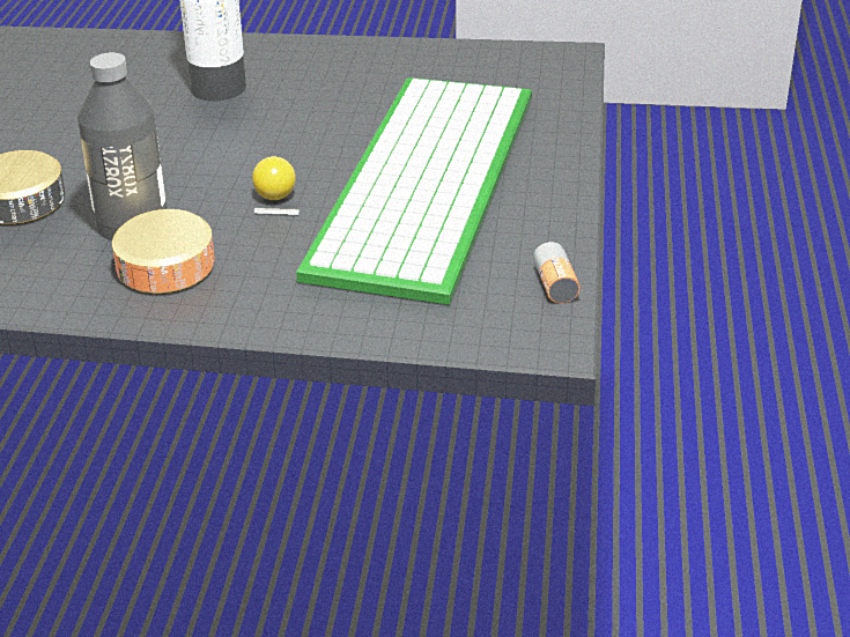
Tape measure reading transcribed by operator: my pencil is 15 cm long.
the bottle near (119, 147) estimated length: 15 cm
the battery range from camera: 106 cm
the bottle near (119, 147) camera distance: 114 cm
